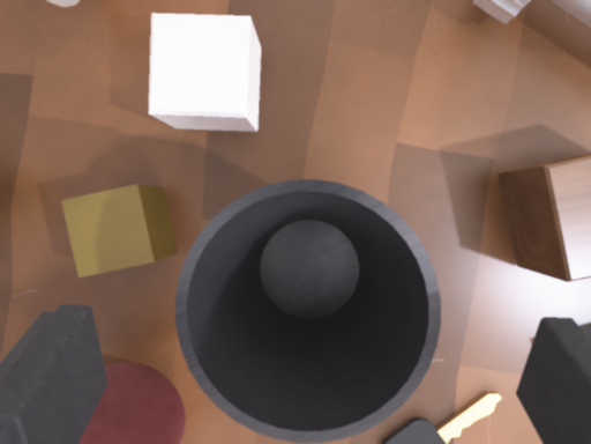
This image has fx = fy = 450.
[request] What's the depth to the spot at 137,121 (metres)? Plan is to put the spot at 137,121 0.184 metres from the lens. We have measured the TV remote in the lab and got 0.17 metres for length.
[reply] 0.192 meters
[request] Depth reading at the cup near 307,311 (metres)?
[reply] 0.188 meters
